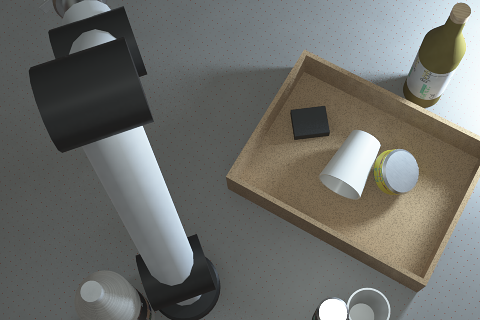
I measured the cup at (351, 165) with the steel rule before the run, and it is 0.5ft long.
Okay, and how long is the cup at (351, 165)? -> 0.5ft
